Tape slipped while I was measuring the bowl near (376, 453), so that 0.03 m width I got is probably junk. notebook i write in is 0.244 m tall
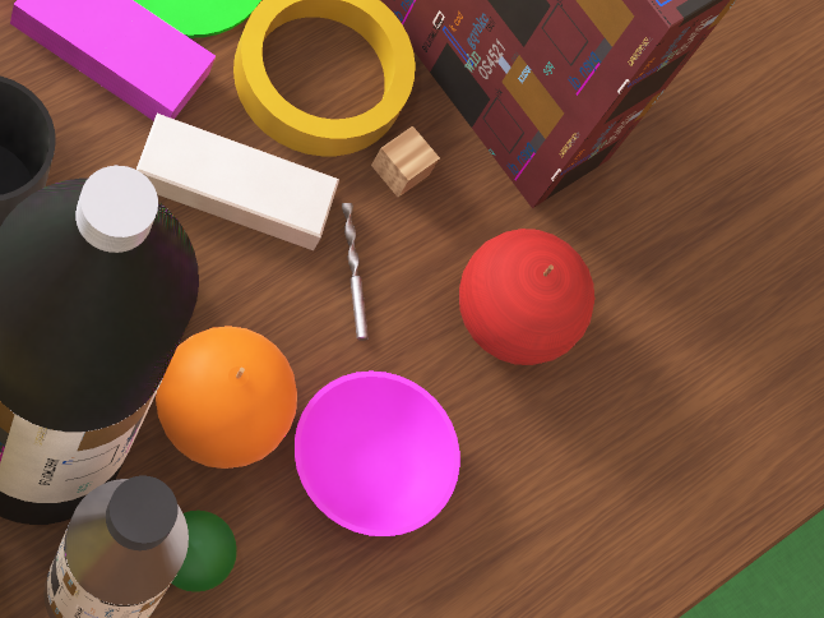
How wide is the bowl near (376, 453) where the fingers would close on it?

0.086 m

